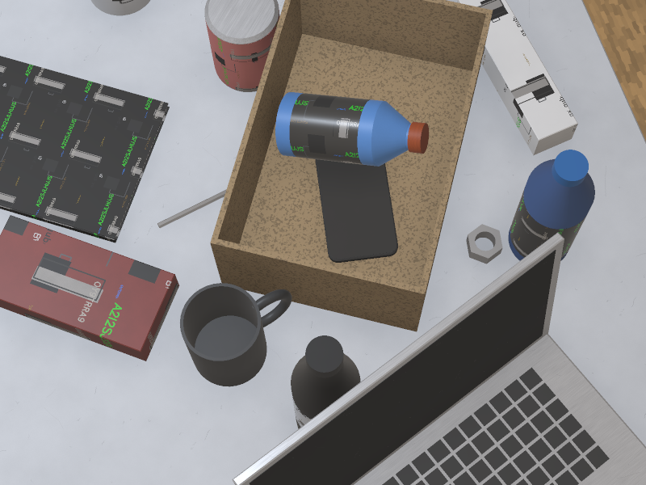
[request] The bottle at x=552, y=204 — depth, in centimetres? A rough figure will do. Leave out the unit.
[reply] 109
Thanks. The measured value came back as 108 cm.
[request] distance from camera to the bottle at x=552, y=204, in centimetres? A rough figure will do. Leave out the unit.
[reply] 108
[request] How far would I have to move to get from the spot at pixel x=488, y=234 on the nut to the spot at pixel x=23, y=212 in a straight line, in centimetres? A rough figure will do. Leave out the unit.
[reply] 47
